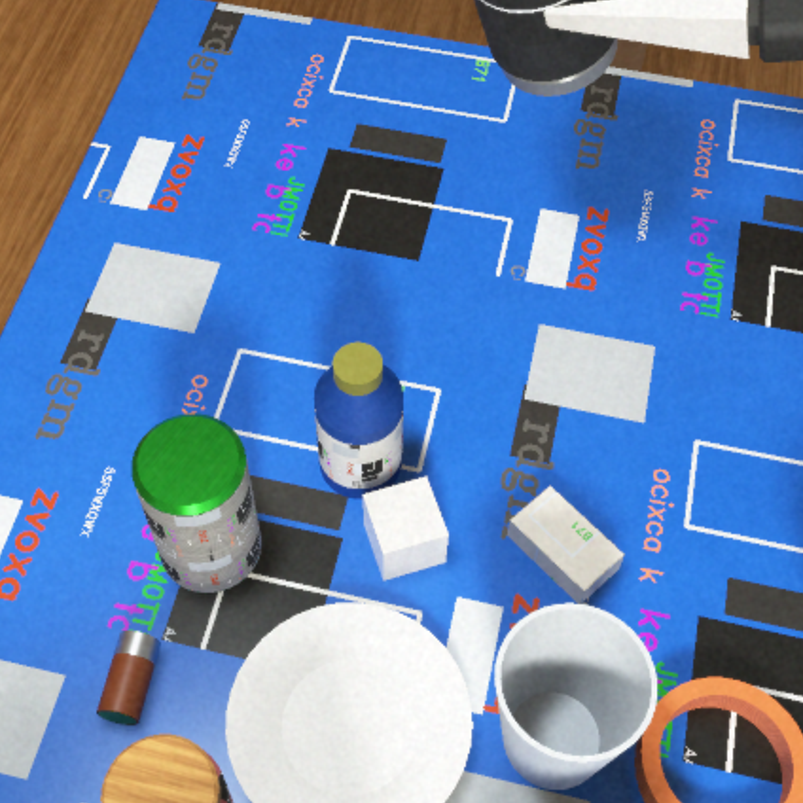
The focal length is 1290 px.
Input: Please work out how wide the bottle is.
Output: I'd estimate 2.1 inches.
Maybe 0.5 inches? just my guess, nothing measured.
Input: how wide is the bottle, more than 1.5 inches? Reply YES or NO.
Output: YES.
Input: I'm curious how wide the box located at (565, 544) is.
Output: Just about 1.6 inches.
